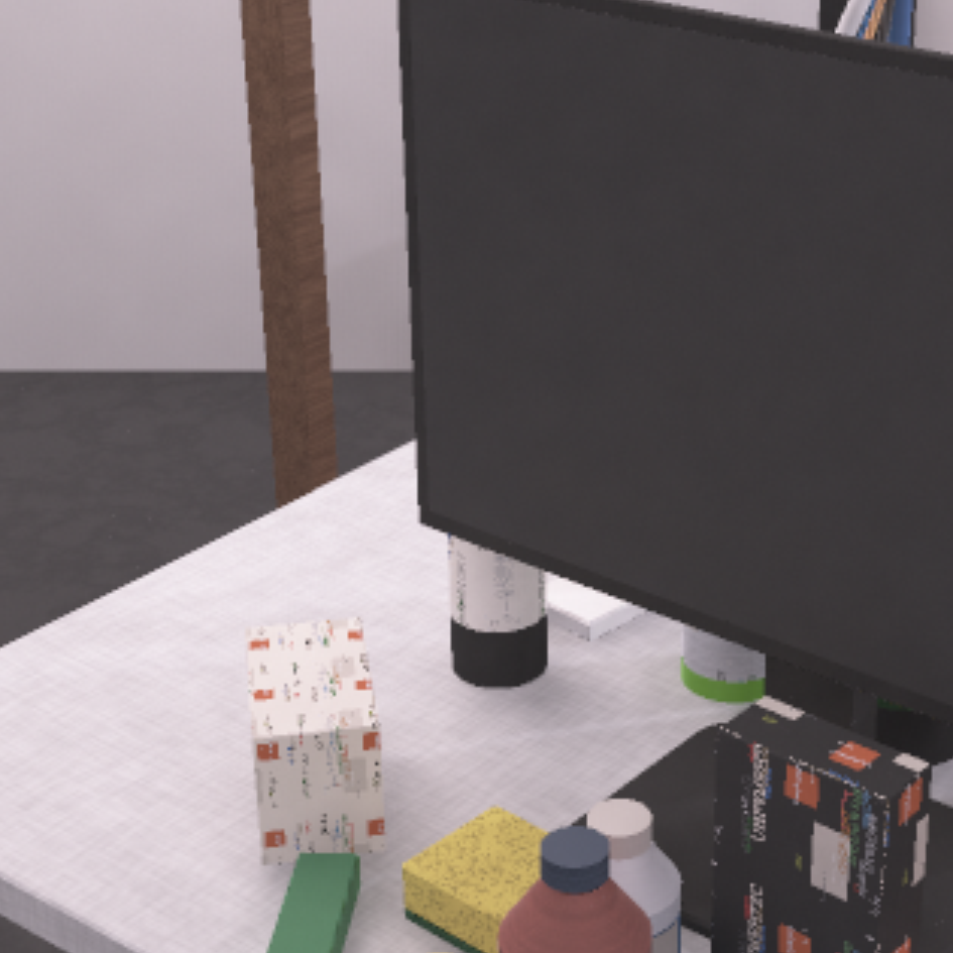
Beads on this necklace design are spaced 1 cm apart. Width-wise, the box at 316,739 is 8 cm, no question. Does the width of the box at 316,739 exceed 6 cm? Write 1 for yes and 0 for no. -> 1
